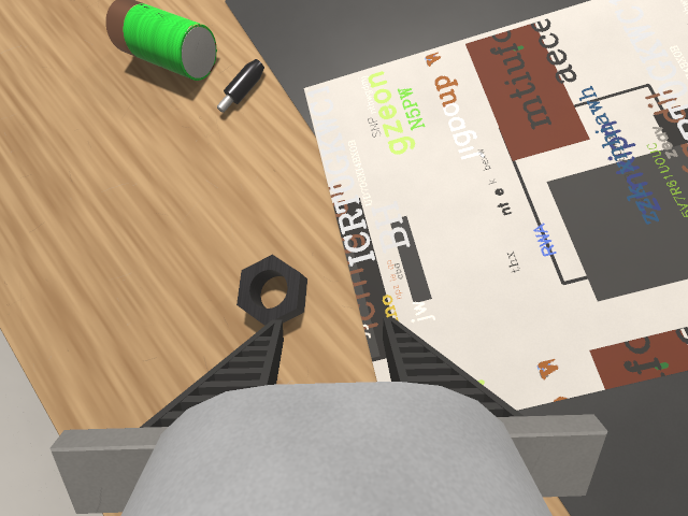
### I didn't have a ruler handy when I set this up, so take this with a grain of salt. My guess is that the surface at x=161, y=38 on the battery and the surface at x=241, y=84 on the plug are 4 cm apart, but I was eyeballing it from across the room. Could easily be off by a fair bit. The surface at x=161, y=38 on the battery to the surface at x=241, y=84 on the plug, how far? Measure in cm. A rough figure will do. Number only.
5

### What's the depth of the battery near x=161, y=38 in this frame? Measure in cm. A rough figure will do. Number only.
24

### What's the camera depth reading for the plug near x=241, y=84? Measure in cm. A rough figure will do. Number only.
24

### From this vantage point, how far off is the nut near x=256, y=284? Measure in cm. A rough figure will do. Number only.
21

